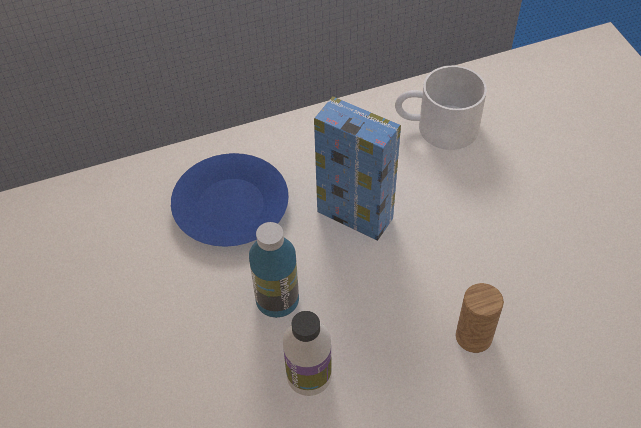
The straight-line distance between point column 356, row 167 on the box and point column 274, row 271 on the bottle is 0.162 m.
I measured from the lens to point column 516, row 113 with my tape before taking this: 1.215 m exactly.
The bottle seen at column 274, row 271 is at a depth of 0.94 m.
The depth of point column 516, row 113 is 1.215 m.
